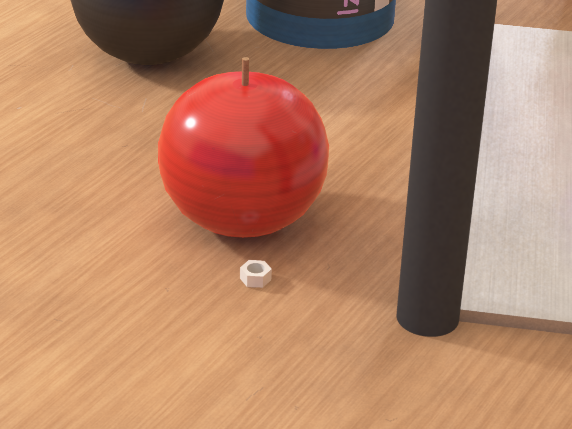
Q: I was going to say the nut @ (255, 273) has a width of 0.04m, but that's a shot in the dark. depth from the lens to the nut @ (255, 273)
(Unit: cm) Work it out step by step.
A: True size ~ 1.1 cm
Opposite edges: (240, 273), (271, 274)
Size in the image = sqrt((271 - 240)**2 + (274 - 273)**2) = 31 px
Focal length ~ 1560 px
Distance from the camera = focal length * true size / size in the image = 1560 * 1.1 / 31 = 55.4 cm
